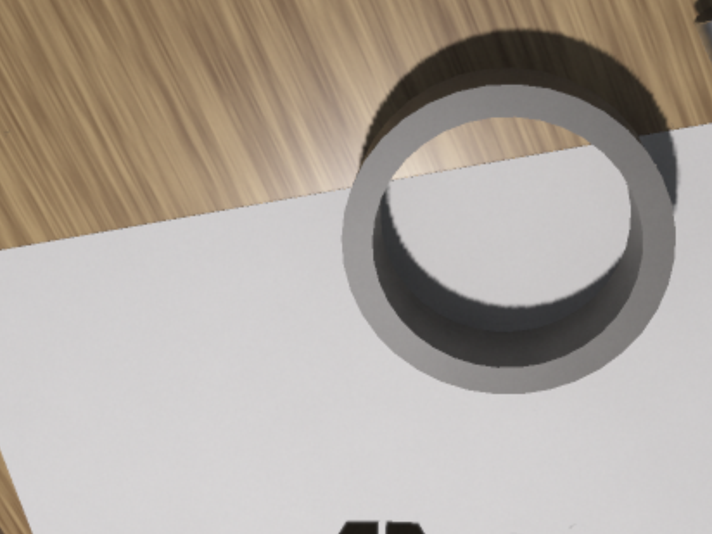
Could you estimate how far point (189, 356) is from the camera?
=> about 32.6 centimetres
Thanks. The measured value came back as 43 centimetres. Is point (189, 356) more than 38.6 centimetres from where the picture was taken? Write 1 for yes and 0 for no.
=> 1
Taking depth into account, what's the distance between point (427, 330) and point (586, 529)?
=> about 13 centimetres
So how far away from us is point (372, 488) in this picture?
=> about 44.4 centimetres
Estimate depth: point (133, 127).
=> about 39.3 centimetres
